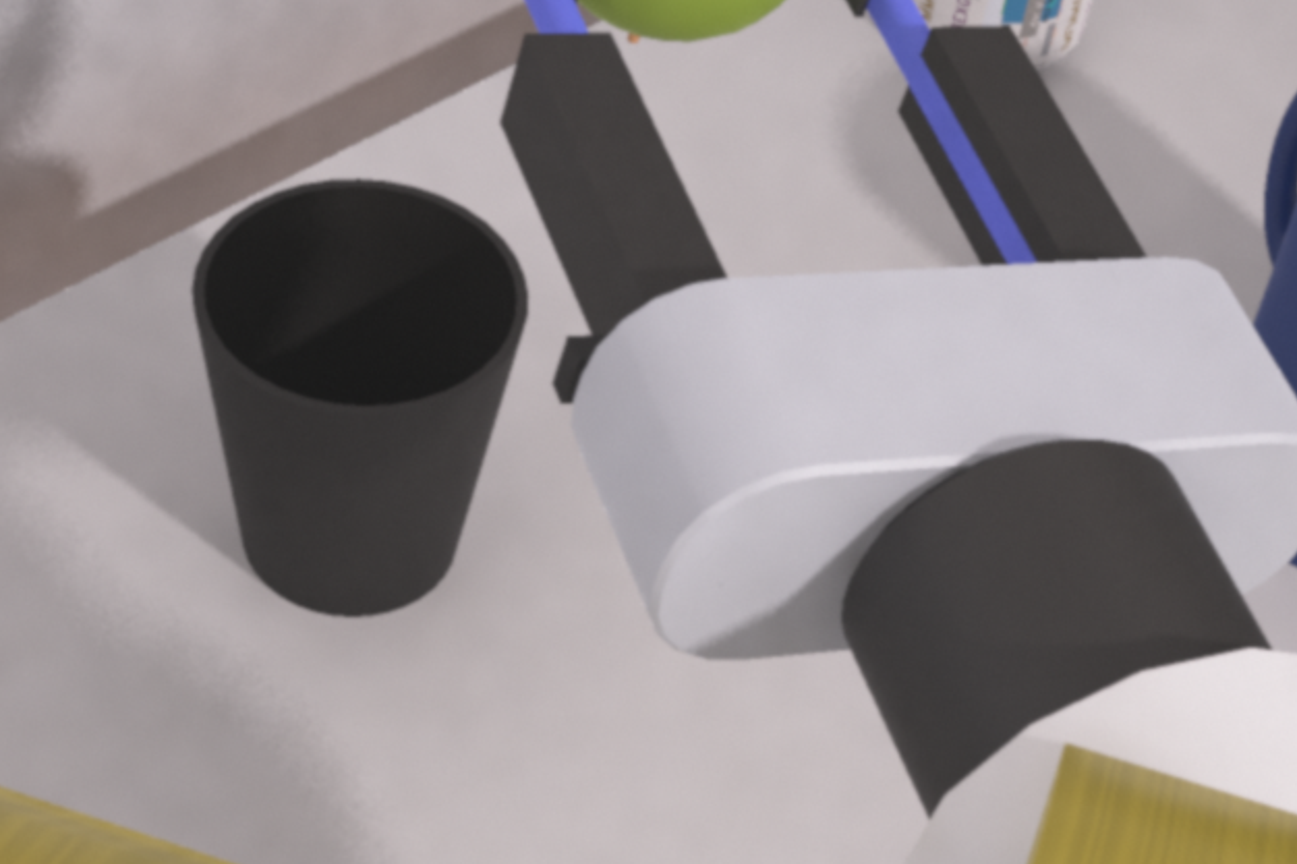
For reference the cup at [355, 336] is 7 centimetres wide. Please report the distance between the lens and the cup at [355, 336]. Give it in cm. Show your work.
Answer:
Physical span ≈ 7.0 cm (your figure)
Edge pixels: (201, 349), (490, 437)
Span in pixels = √((490 - 201)² + (437 - 349)²) = 302 px
Focal length ≈ 3050 px
Depth = focal length × physical span / span in pixels = 3050 × 7.0 / 302 = 70.7 cm
